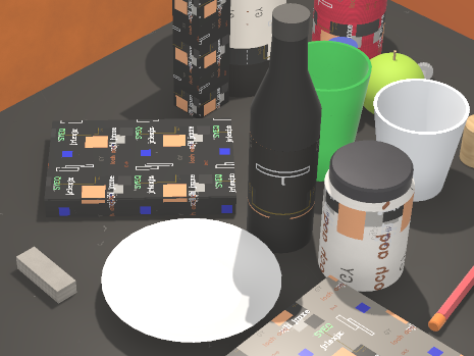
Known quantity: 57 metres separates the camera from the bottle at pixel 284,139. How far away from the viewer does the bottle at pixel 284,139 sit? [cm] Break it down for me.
57 metres can't be right, so I'll go by the picture.
True size: about 5.8 cm
Edges: (250, 125), (319, 130)
Size in pixels = sqrt((319 - 250)^2 + (130 - 125)^2) = 69 px
Focal length: about 1300 px
Distance = focal length * true size / size in pixels = 1300 * 5.8 / 69 = 109.3 cm
